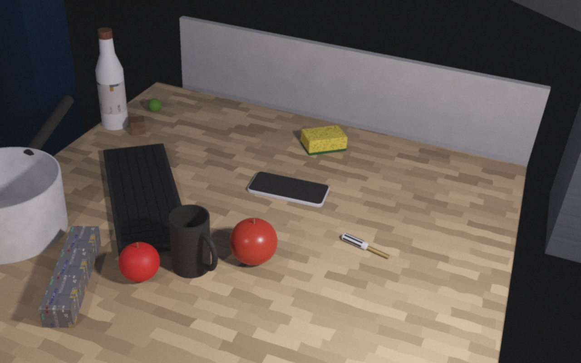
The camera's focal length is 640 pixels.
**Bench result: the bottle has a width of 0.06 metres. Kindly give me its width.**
0.06 metres

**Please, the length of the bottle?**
~0.24 metres

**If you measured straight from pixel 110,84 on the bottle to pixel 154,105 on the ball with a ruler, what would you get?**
~0.15 metres

